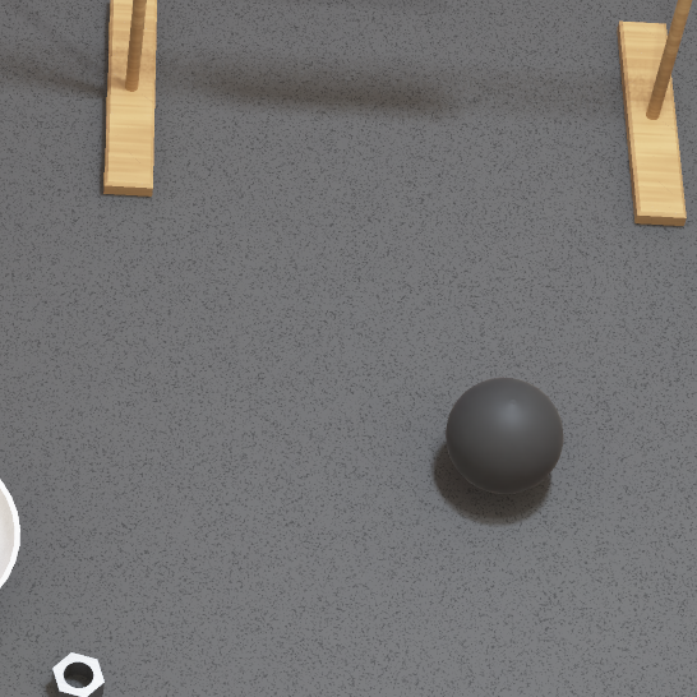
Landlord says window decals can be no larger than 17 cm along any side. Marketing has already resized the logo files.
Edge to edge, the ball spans 6 cm.
